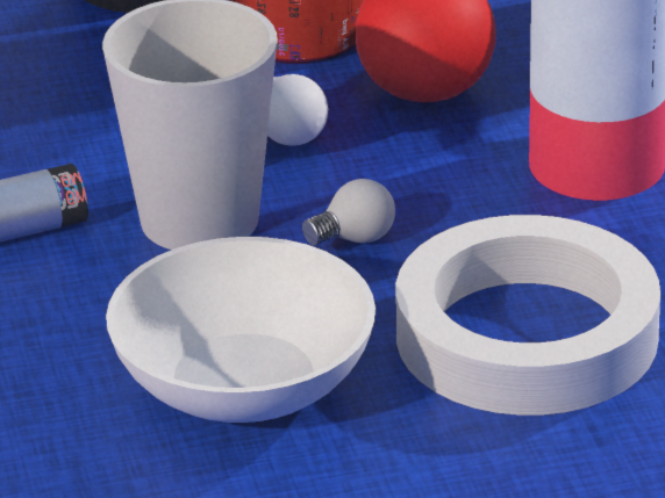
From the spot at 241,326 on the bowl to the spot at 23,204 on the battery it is 0.12m.
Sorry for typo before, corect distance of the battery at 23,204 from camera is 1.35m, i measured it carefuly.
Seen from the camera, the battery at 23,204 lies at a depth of 1.35m.
